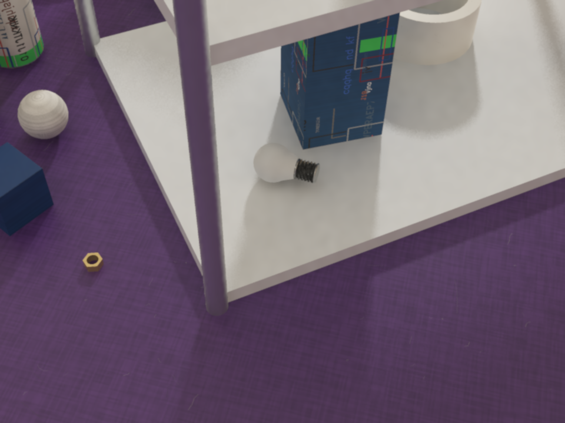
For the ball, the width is 40 millimeters.
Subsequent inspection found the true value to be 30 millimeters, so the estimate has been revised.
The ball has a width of 30 millimeters.
